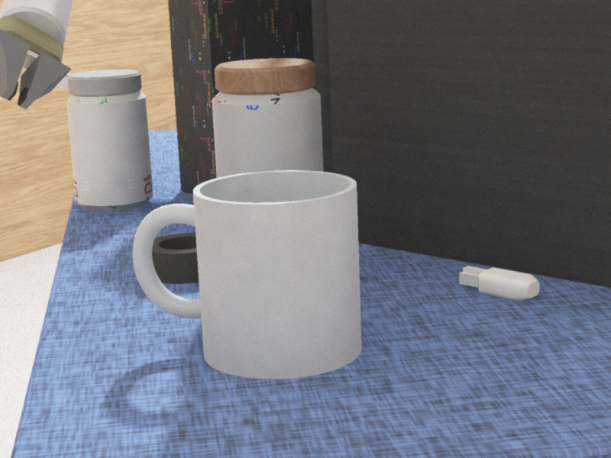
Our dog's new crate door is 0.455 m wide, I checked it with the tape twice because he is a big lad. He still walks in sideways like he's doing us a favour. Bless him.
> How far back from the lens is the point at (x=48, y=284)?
Maybe 4.094 m.
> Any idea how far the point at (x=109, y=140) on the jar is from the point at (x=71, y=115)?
Approximately 0.037 m.
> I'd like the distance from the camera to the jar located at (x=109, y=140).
Looks like 0.877 m.
